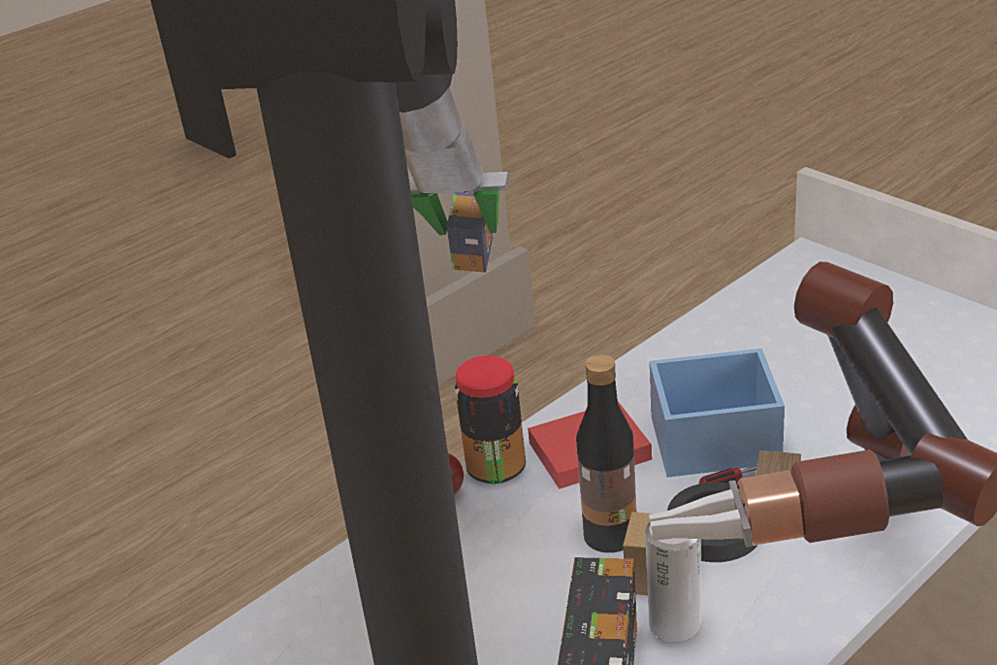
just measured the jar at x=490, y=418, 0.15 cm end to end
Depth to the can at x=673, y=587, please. 1.3m
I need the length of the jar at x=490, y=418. Roughly 0.15m. The 0.15 cm figure must have the wrong number or unit.
